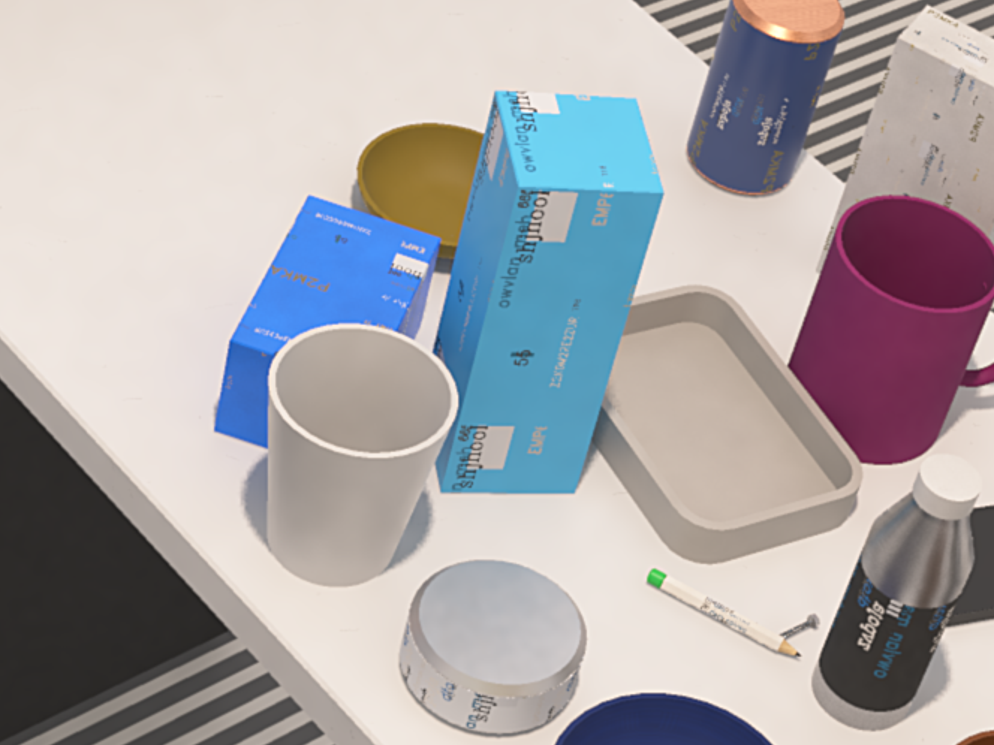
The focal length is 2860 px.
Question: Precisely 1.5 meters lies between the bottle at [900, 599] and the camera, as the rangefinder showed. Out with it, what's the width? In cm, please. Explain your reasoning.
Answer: Distance = 150.0 cm (as stated)
Opposite edges: (854, 571), (951, 611)
Span in pixels = √((951 - 854)² + (611 - 571)²) = 105 px
Real span = distance · span in pixels / focal length = 150.0 · 105 / 2860 = 5.5 cm
